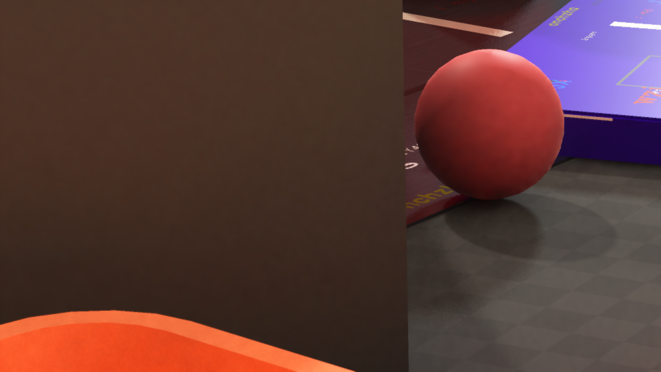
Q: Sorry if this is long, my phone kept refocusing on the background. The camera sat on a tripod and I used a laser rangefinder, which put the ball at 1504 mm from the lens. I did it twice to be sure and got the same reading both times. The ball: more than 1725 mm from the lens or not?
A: nope
